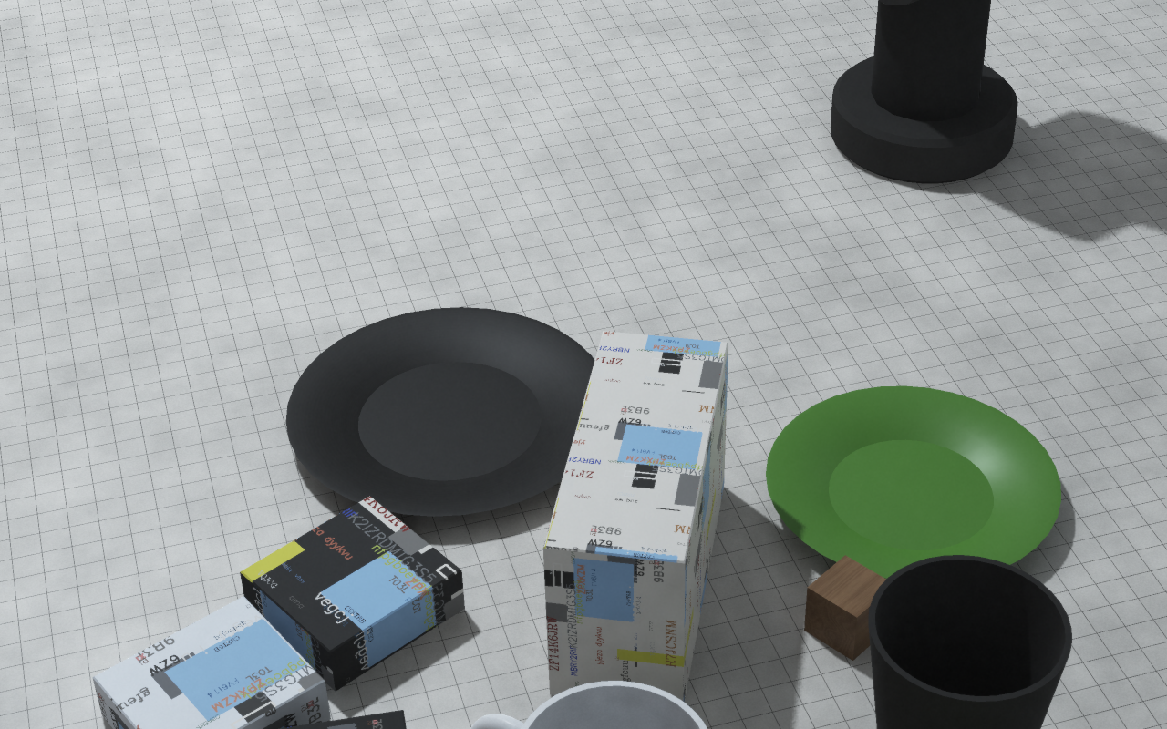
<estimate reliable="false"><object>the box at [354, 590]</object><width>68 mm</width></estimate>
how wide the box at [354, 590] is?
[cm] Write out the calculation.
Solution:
Distance from the camera ≈ 103.8 cm
Edges: (281, 635), (426, 542)
Size in pixels = √((426 - 281)² + (635 - 542)²) = 172 px
Focal length ≈ 2020 px
Physical size = distance from the camera × size in pixels / focal length = 103.8 × 172 / 2020 = 8.8 cm
